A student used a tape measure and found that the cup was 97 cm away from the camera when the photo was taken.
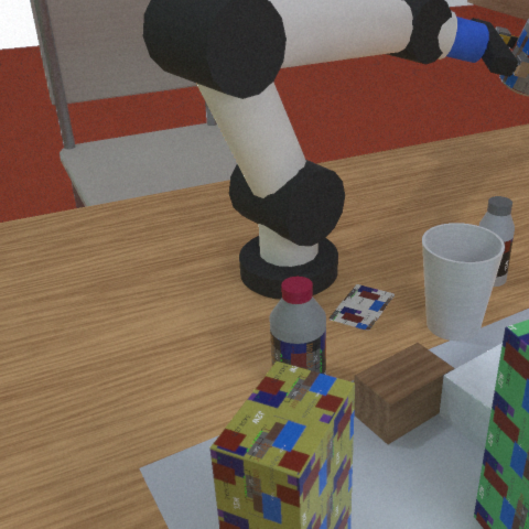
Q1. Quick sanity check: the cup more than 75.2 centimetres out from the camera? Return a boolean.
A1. true

